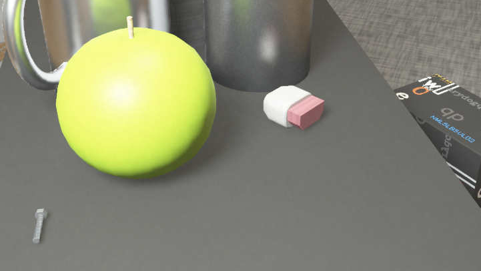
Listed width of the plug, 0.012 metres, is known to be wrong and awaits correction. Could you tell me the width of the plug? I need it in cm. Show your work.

Depth ≈ 36.3 cm
Opposite edges: (266, 96), (317, 119)
Span in pixels = sqrt((317 - 266)^2 + (119 - 96)^2) = 56 px
Focal length ≈ 630 px
True span = depth * span in pixels / focal length = 36.3 * 56 / 630 = 3.2 cm
